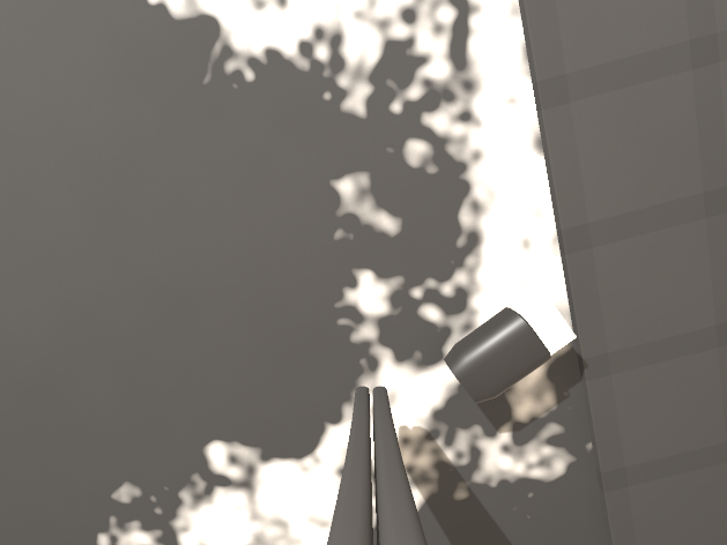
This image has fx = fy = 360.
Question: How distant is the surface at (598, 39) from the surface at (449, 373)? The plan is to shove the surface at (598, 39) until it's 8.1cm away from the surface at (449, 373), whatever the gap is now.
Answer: 11.2cm

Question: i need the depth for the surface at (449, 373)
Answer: 12.3cm

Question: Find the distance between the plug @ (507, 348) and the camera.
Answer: 10.6cm

